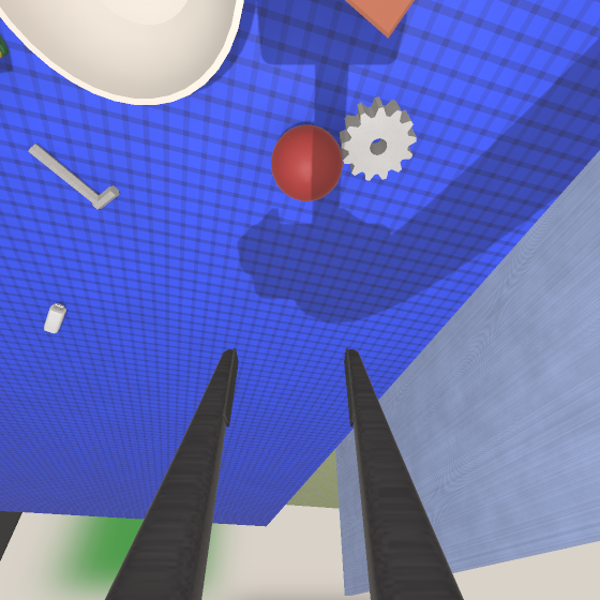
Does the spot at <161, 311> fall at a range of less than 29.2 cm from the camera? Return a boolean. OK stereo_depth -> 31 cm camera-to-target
false
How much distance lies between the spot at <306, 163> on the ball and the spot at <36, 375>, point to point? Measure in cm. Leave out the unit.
38
